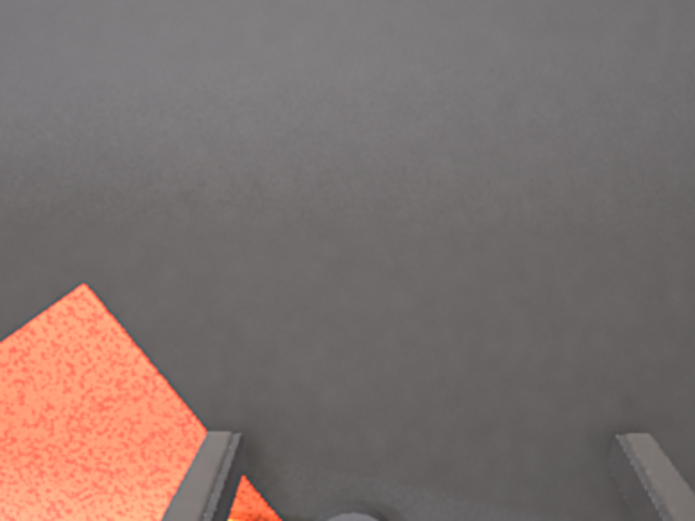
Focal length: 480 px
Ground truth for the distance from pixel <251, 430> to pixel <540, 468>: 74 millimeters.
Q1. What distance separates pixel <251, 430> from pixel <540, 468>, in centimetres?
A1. 7.4

